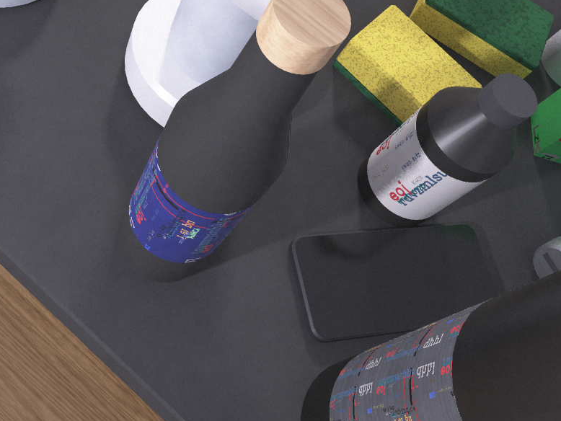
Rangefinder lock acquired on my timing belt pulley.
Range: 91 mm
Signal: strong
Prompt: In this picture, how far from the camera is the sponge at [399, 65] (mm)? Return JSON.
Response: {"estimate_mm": 519}

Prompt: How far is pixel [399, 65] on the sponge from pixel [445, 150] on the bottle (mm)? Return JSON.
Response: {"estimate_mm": 124}

